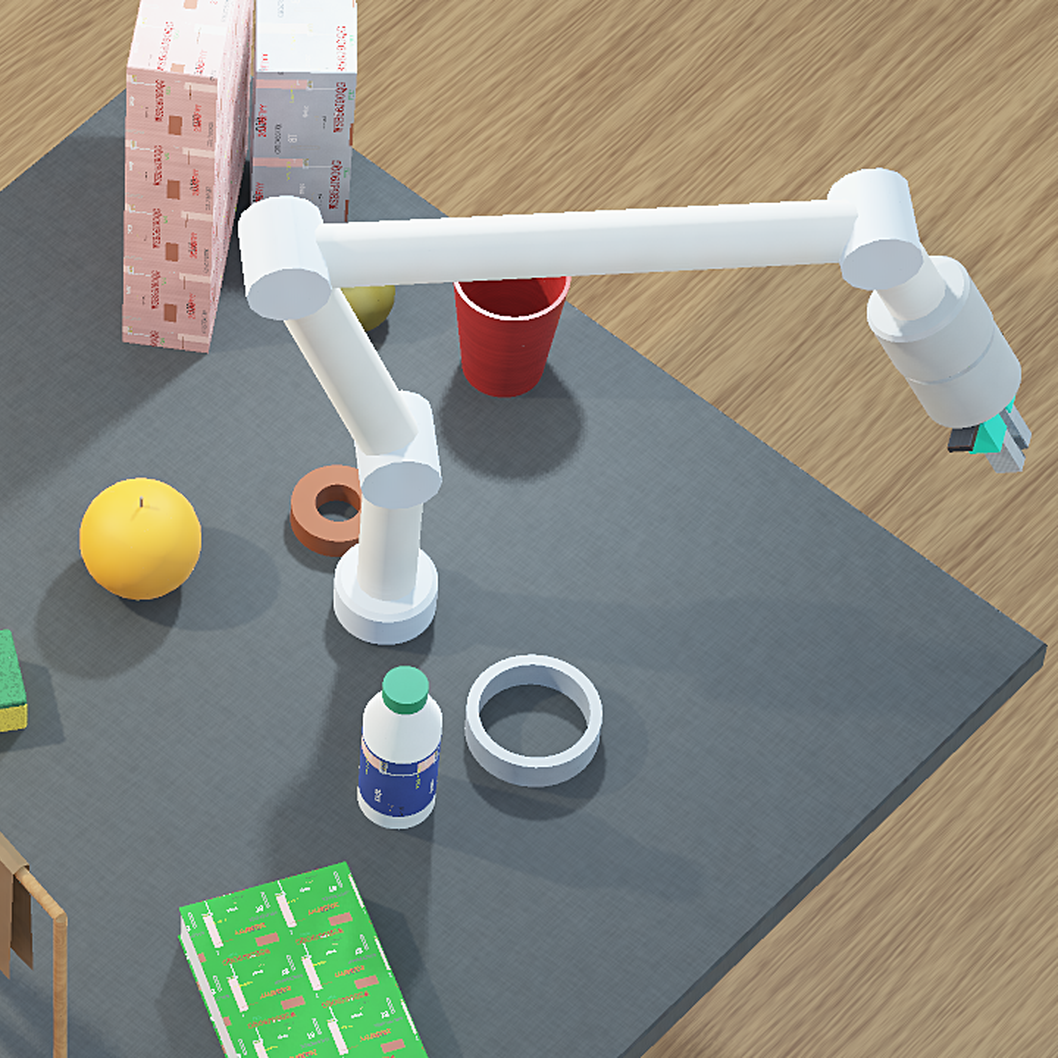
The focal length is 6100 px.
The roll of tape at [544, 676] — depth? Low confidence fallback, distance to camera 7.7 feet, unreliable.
13.6 feet
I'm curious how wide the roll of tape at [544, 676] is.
0.3 feet
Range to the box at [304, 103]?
14 feet
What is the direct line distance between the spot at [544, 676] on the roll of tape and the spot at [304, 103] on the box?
1.5 feet
